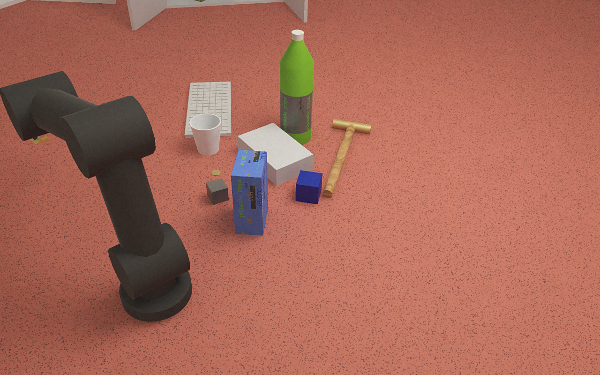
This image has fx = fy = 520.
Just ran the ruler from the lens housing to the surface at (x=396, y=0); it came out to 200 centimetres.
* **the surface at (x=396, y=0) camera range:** 200 centimetres
